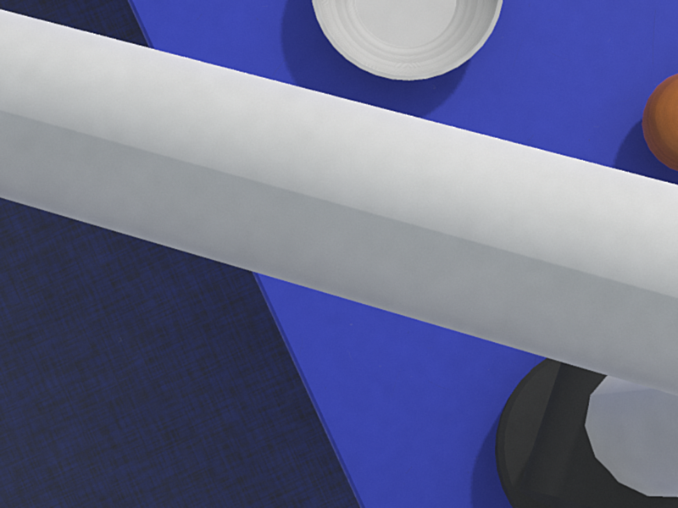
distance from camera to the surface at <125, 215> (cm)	106
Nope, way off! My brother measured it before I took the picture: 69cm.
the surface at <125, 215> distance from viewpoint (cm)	69
